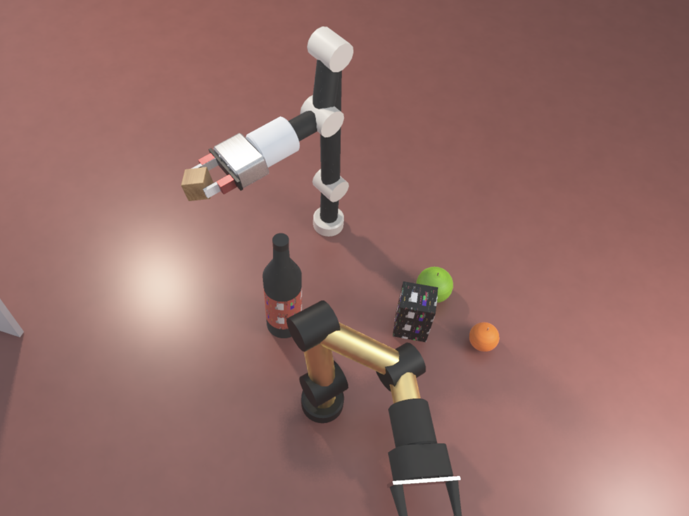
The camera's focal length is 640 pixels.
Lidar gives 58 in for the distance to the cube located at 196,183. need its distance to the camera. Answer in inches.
58 in.
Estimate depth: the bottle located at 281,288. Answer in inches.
Roughly 64.7 in.
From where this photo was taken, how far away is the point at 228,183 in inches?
Roughly 58.3 in.
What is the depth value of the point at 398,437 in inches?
Roughly 58 in.
